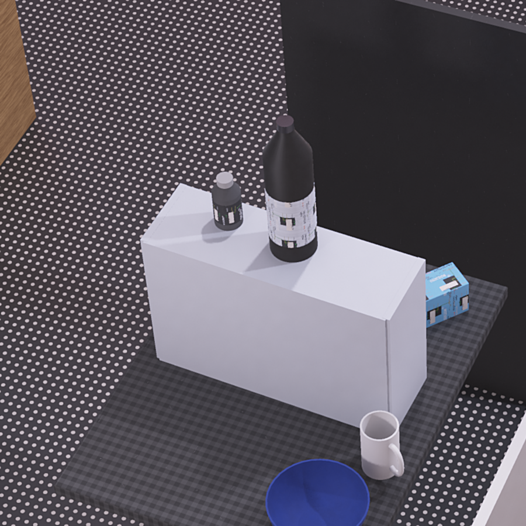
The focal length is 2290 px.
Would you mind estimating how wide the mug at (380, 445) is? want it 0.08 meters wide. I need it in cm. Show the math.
Distance from the camera ≈ 415.3 cm
Opposite edges: (361, 446), (398, 444)
Apparent span = sqrt((398 - 361)^2 + (446 - 444)^2) = 37 px
True span = distance from the camera * apparent span / focal length = 415.3 * 37 / 2290 = 6.7 cm
